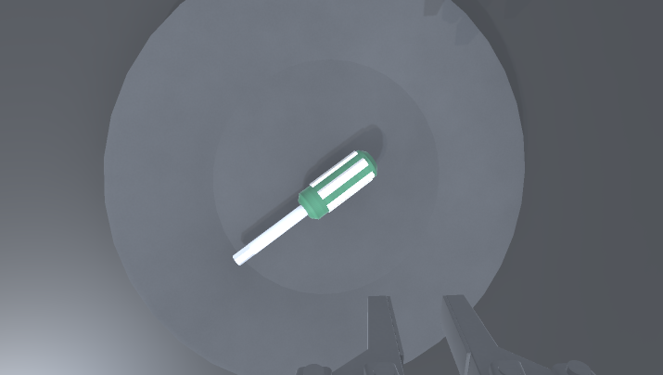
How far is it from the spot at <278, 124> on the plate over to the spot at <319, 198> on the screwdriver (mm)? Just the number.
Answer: 45
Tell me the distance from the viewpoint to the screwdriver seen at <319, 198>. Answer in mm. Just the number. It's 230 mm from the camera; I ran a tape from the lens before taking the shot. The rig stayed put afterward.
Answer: 230
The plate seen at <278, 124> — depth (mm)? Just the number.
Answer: 238
